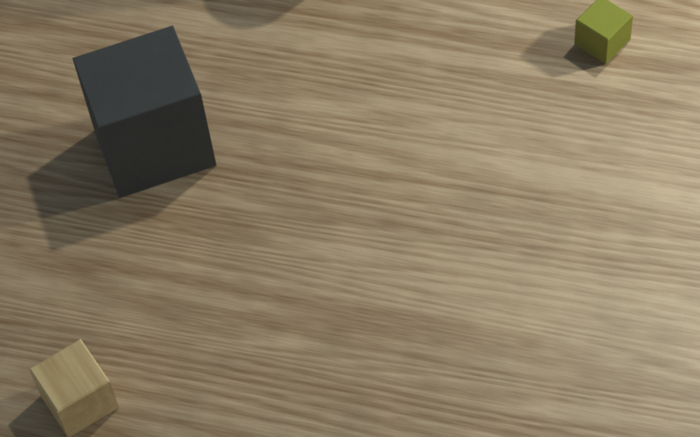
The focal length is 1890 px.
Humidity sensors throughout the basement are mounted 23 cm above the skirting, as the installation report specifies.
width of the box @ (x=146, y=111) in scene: 8 cm
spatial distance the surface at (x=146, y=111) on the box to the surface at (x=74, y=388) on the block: 21 cm
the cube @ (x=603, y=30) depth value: 150 cm
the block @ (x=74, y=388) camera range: 135 cm
